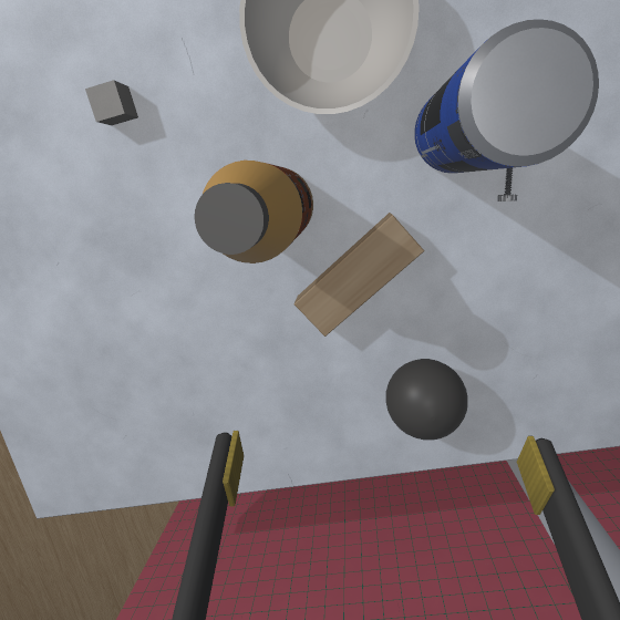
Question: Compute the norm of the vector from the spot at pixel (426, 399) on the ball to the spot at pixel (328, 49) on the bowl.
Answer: 0.235 m

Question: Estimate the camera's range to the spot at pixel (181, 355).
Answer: 0.364 m

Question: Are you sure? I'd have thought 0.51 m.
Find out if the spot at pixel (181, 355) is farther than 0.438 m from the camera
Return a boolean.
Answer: false

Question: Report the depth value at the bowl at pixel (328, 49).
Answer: 0.294 m

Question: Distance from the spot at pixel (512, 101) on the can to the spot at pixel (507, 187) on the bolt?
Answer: 0.138 m

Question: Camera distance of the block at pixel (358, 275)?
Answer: 0.308 m

